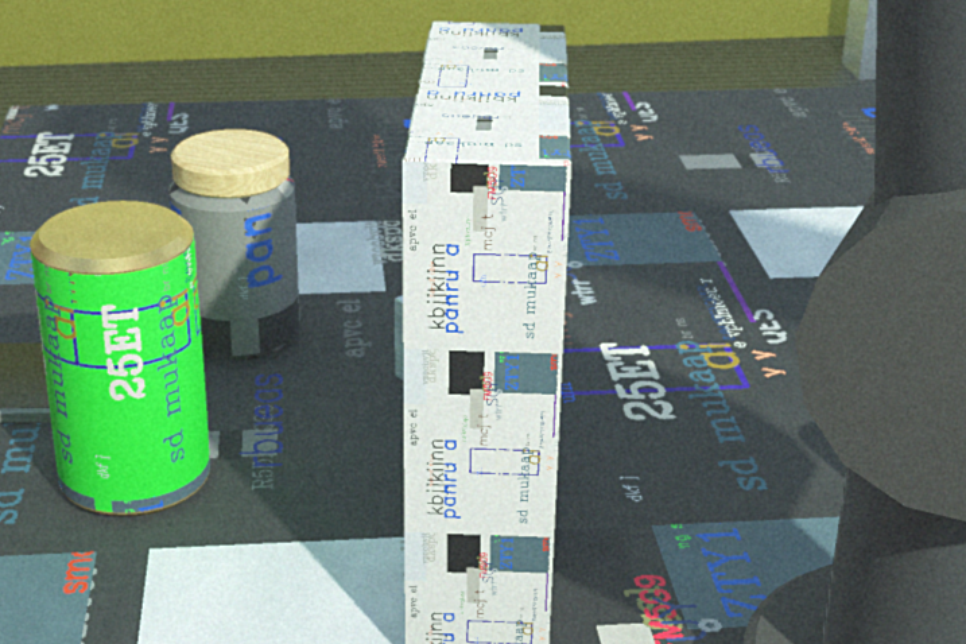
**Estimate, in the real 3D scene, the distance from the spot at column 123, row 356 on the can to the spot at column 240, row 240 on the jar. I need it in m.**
It comes to 0.141 metres.

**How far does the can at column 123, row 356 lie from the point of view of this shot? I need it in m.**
About 0.65 metres from the camera.

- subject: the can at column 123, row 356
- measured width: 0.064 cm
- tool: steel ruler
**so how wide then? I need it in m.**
0.064 cm can't be right. It looks like about 0.064 metres.

